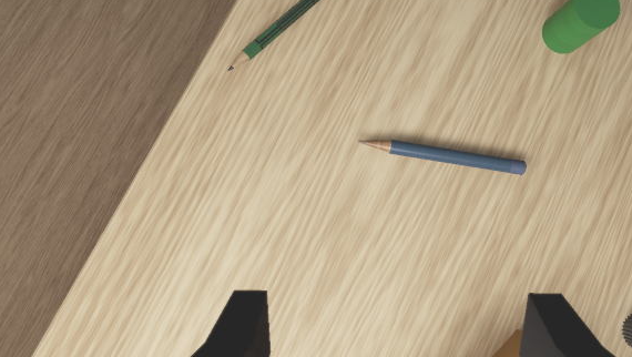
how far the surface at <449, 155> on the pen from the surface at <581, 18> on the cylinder 4.5 inches
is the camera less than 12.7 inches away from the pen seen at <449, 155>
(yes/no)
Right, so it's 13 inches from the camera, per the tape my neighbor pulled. no
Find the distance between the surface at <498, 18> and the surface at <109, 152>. 38.6 inches
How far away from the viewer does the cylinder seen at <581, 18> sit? 11.9 inches
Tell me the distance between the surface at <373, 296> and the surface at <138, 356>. 5.8 inches
